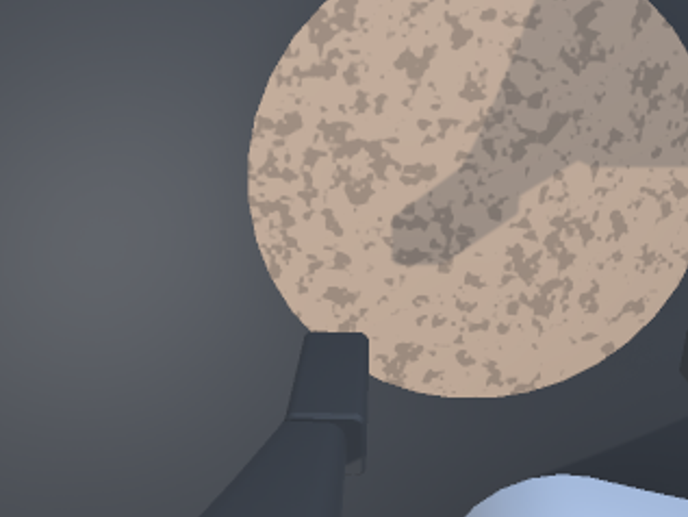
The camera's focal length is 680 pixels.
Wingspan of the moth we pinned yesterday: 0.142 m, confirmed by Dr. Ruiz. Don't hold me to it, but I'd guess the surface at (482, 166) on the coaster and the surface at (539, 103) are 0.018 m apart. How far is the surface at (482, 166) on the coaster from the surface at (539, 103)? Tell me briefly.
They're about 0.015 m apart.
